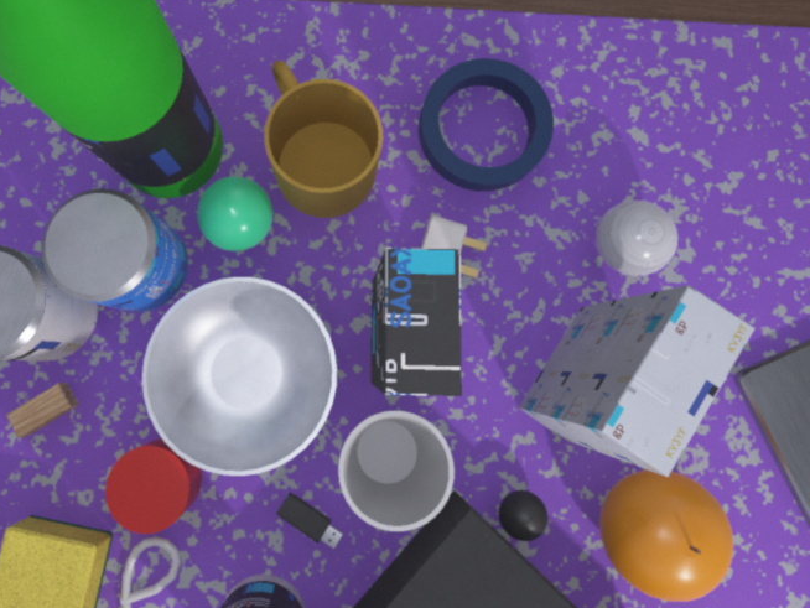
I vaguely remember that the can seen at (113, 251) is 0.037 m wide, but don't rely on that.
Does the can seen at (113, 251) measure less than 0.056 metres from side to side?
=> no
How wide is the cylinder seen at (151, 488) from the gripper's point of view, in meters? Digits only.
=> 0.056
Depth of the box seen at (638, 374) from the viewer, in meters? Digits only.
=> 0.377
